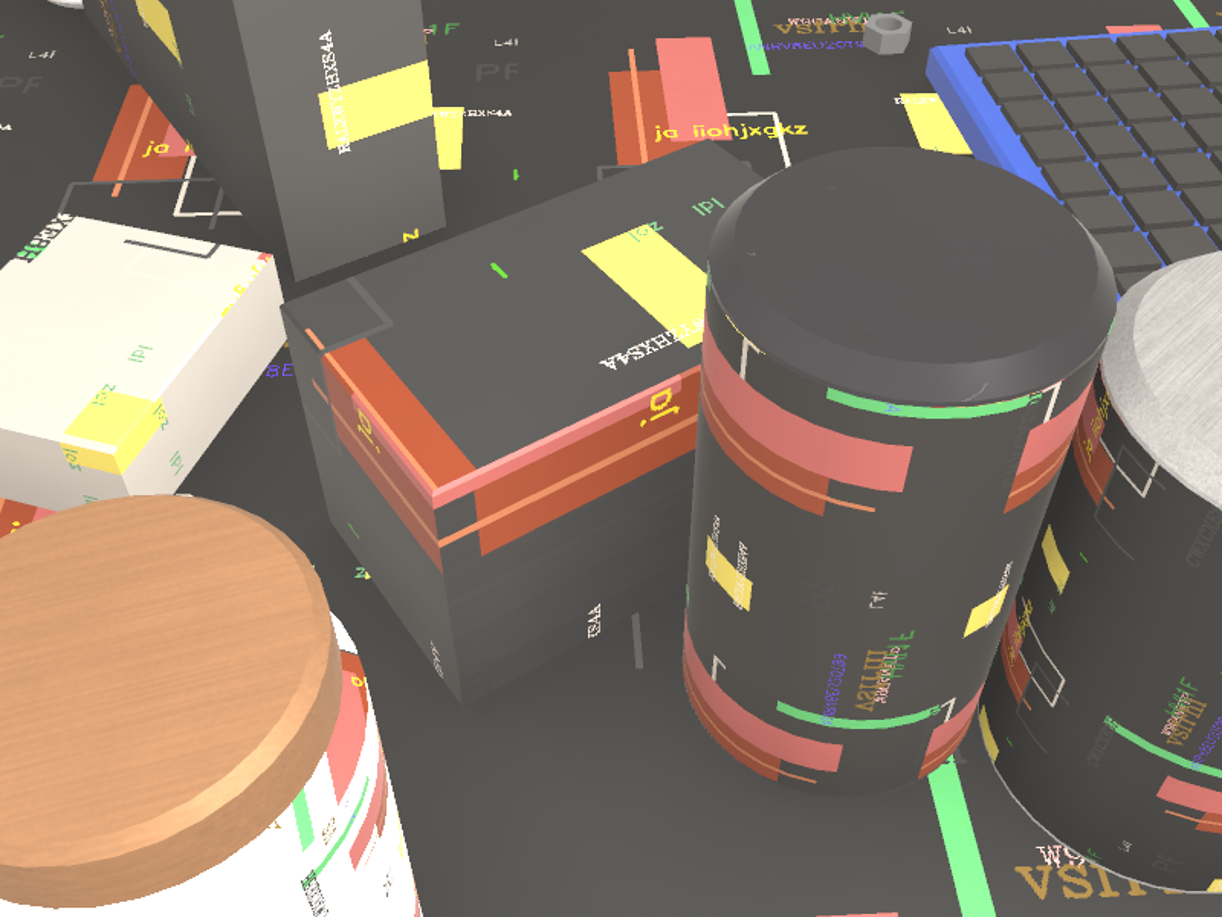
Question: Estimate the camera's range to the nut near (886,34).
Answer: The camera is separated from the nut near (886,34) by 490 millimeters.

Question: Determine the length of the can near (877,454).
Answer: The span of the can near (877,454) along its longest direction is 131 millimeters.

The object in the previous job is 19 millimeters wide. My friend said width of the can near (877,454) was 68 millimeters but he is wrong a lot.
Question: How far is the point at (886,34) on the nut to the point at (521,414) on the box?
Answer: A string stretched from the point at (886,34) on the nut to the point at (521,414) on the box would measure 305 millimeters.

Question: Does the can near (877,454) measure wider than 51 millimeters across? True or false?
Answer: true

